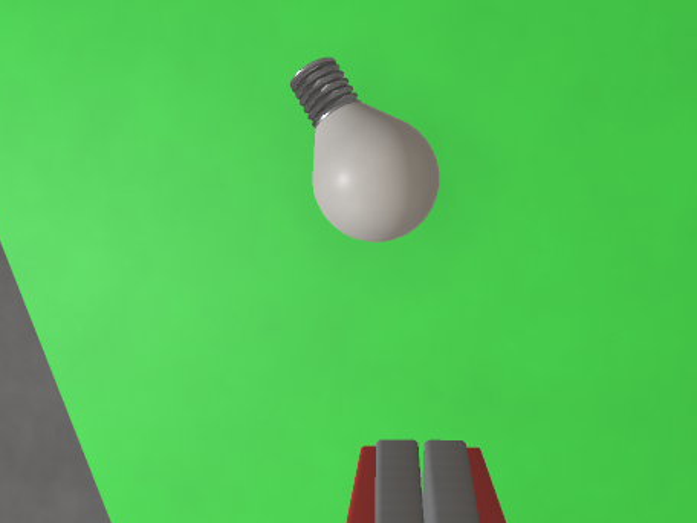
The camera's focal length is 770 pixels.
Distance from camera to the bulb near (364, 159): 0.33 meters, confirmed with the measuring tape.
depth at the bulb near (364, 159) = 0.33 meters
